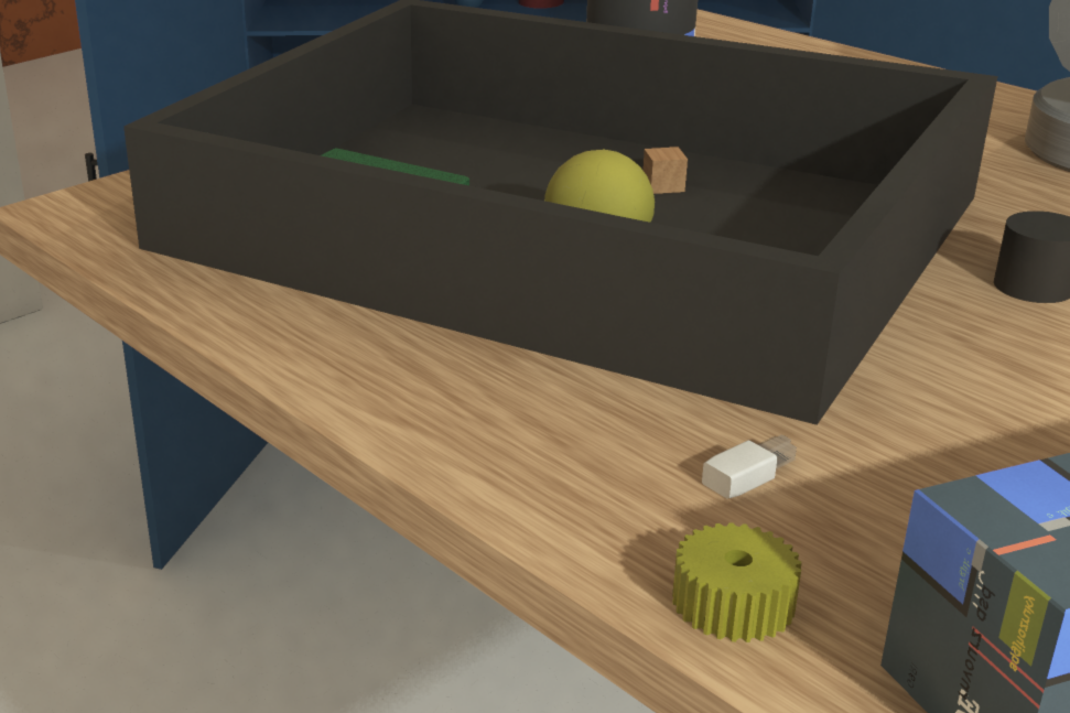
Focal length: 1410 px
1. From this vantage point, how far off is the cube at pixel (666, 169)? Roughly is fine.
86 centimetres, roughly.
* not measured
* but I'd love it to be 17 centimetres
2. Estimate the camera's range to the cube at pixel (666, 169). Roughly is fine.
Approximately 86 centimetres.
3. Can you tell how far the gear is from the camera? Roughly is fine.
Around 51 centimetres.
